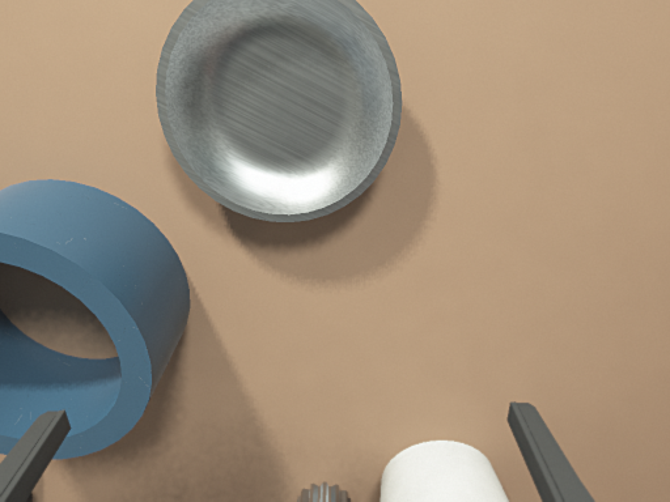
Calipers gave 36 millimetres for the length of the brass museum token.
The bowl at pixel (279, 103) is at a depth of 173 millimetres.
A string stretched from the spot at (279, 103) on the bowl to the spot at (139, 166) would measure 60 millimetres.
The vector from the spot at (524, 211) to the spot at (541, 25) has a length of 67 millimetres.
